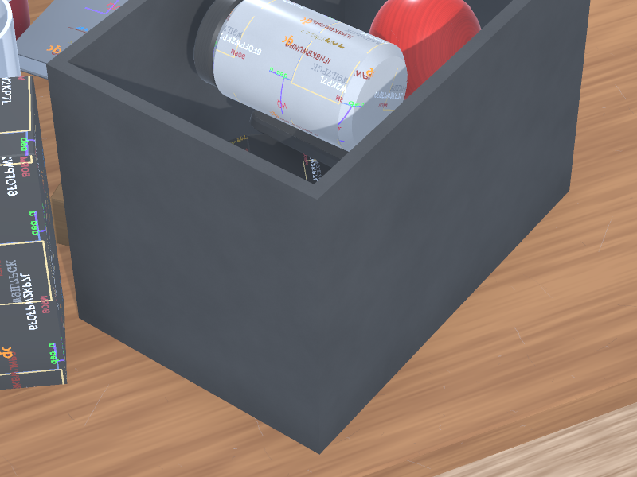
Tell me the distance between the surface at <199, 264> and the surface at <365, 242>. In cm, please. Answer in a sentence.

The distance from the surface at <199, 264> to the surface at <365, 242> is 10.6 centimeters.

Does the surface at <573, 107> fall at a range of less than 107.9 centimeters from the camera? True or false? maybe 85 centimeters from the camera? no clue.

False.

